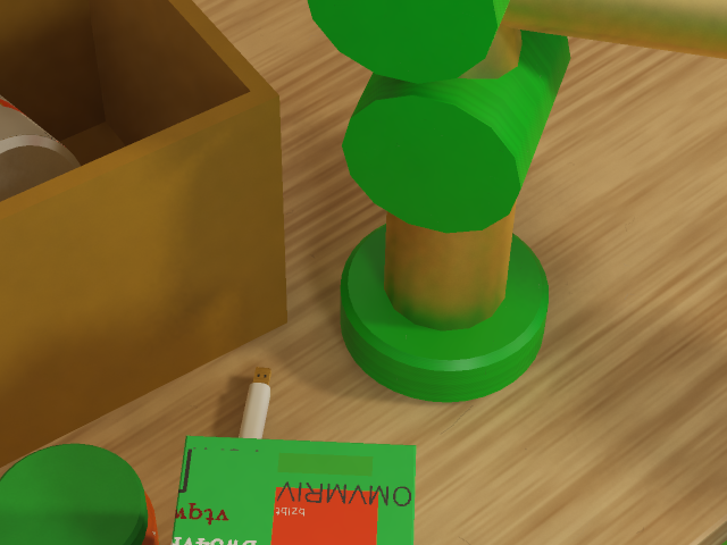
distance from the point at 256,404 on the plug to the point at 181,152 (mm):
156
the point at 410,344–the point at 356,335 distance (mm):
31
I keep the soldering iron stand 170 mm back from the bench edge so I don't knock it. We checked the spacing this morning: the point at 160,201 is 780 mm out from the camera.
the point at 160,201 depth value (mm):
780
